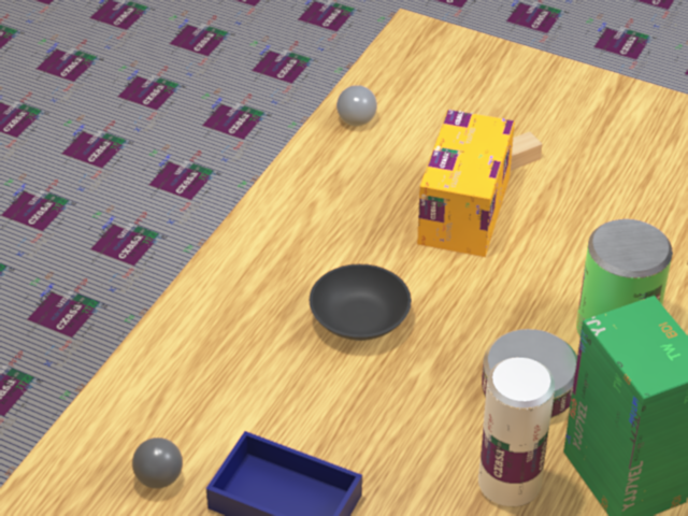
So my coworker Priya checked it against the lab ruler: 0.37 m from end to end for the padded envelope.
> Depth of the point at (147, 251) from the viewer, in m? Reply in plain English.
The camera sees the point at (147, 251) at a depth of 2.46 m.
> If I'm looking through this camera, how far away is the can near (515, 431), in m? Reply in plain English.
The depth at the can near (515, 431) is 1.3 m.
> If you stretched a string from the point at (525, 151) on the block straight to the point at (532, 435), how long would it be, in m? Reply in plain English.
Measured in 3D, the distance from the point at (525, 151) on the block to the point at (532, 435) is 0.44 m.
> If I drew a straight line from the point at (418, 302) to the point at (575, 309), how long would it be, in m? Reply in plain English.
In the real scene, the point at (418, 302) and the point at (575, 309) are separated by 0.15 m, point to point.
